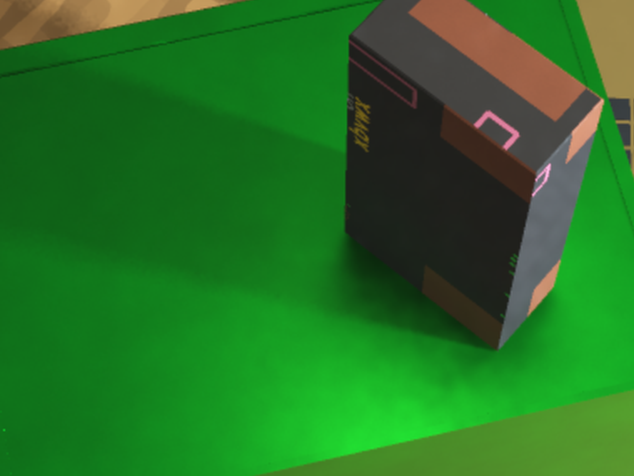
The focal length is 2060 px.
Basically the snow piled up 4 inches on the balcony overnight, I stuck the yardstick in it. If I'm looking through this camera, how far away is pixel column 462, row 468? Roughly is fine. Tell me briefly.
About 37 inches from the camera.
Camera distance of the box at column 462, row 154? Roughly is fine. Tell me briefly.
Close to 30 inches.
